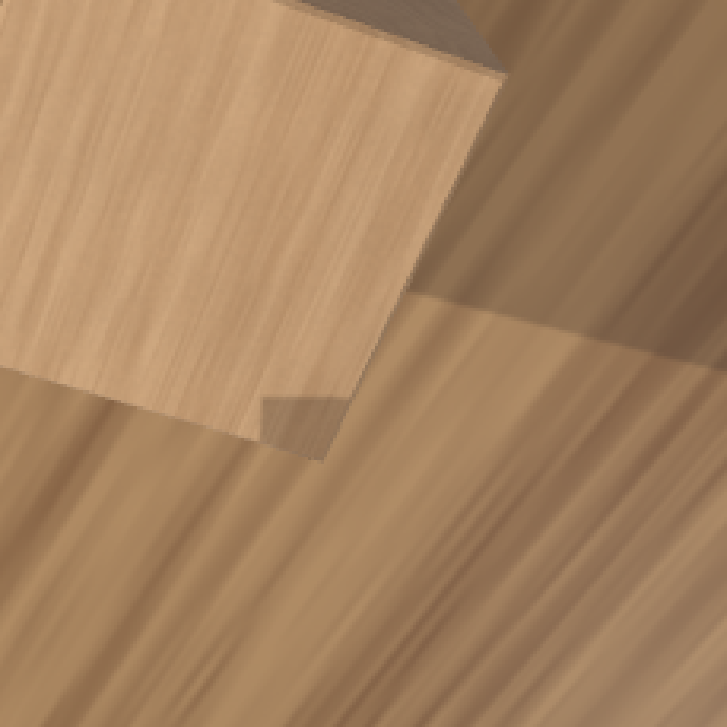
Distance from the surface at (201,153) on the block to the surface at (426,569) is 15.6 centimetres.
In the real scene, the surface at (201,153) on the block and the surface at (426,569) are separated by 15.6 centimetres, point to point.
